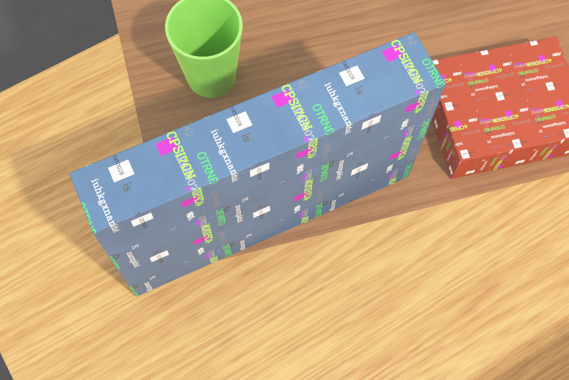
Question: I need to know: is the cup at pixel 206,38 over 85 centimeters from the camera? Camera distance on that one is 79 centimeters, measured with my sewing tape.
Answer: nope

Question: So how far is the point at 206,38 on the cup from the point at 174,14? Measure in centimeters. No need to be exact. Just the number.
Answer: 6

